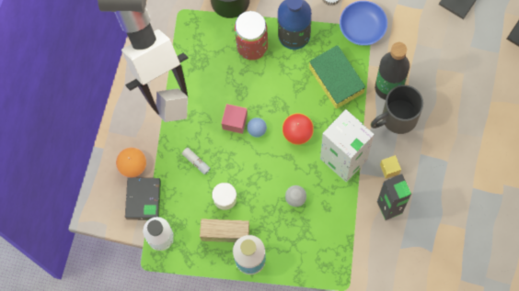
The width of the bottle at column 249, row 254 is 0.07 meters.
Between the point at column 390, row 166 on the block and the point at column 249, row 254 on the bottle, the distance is 0.43 meters.
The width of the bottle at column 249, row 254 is 0.07 meters.
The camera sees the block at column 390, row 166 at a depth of 2.76 meters.
